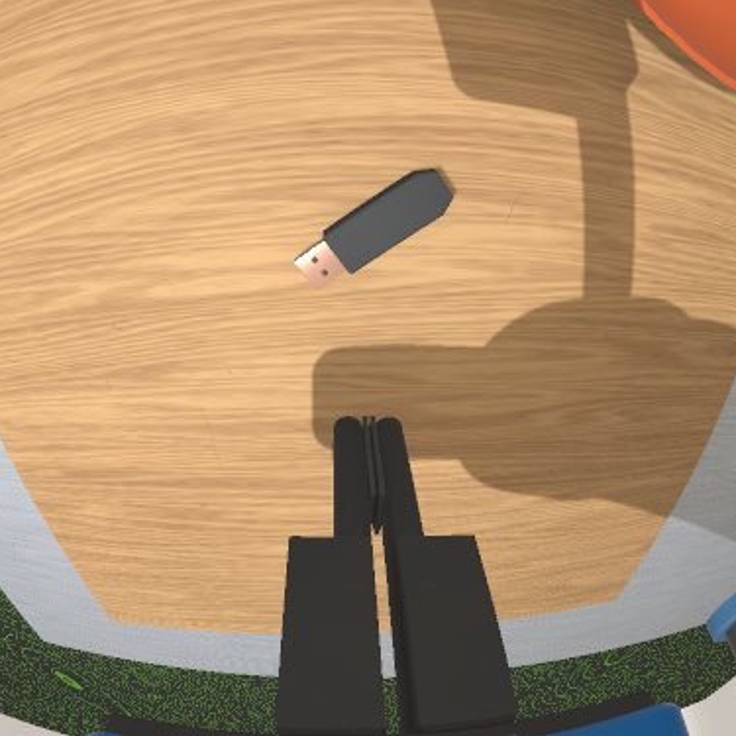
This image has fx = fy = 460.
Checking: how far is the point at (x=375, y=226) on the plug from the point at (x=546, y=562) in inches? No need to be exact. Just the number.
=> 8
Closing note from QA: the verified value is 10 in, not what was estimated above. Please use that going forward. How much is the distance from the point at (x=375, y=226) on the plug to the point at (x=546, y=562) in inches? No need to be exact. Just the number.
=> 10
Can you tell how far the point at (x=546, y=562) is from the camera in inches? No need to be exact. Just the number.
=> 11
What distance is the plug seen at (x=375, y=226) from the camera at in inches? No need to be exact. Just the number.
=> 6
